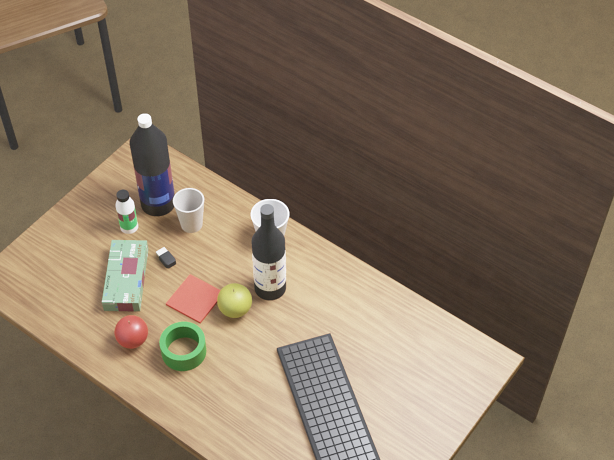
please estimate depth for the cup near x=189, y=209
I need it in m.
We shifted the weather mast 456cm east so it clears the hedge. 2.79
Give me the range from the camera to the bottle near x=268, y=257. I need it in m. 2.52
